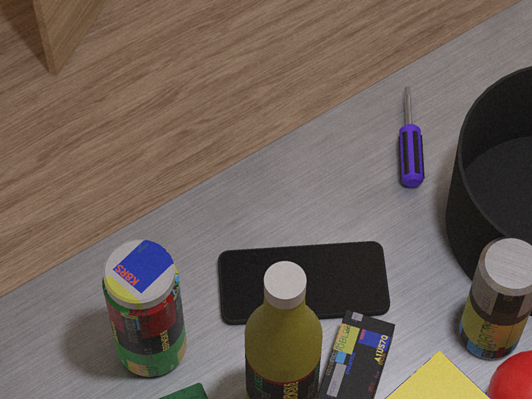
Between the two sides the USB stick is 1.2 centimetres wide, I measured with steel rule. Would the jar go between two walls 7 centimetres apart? yep
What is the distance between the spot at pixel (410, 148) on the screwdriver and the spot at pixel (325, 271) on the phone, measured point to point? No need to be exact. ~15 centimetres
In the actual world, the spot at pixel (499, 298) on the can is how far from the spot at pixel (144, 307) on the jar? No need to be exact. ~28 centimetres
